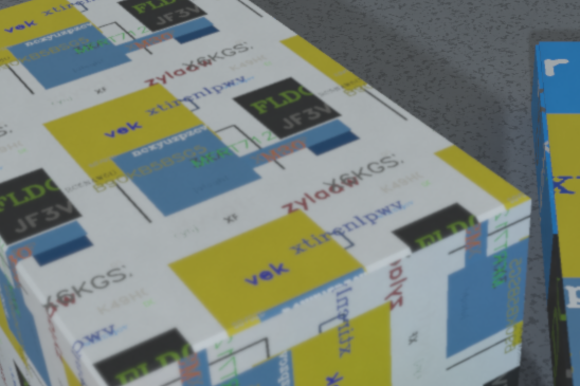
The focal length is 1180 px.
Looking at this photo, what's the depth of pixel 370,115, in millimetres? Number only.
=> 222
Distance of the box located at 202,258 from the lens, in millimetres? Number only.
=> 190
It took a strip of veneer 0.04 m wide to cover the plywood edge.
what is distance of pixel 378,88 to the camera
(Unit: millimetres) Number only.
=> 363
